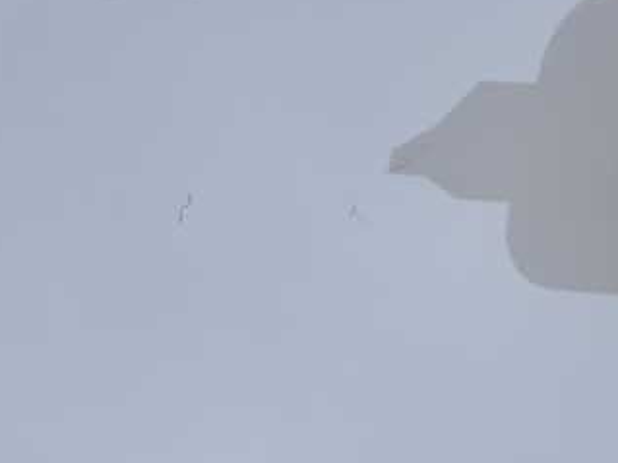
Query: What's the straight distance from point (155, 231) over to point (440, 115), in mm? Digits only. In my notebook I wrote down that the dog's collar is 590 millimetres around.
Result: 78
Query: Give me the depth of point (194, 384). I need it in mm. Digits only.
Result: 213
